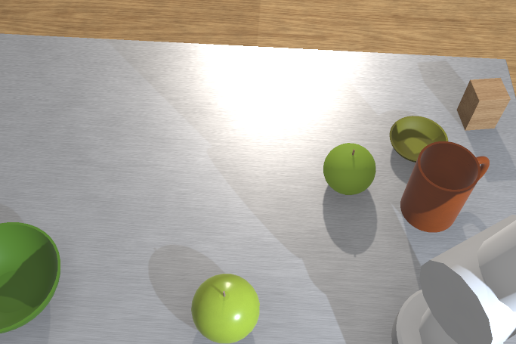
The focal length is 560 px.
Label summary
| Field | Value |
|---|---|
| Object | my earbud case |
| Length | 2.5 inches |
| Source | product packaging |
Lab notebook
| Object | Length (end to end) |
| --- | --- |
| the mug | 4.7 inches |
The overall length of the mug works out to 4.7 inches.
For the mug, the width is 2.8 inches.
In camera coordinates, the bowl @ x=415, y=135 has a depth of 32.3 inches.
